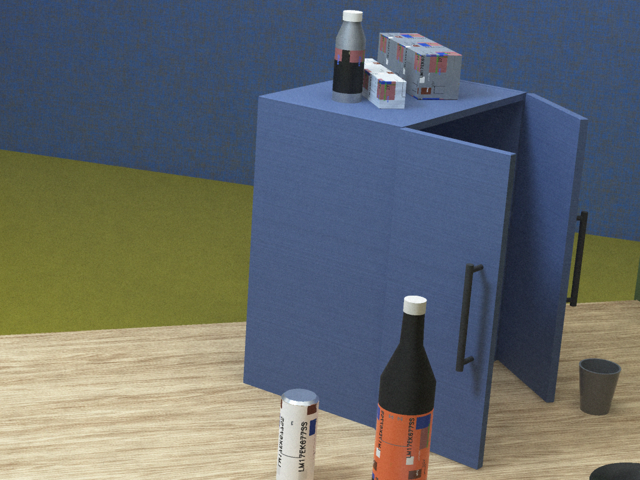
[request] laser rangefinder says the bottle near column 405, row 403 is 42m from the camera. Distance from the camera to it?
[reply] I think there's been a mix-up: it looks like 1.95m, not 42m.
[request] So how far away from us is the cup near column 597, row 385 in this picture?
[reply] 2.35m.
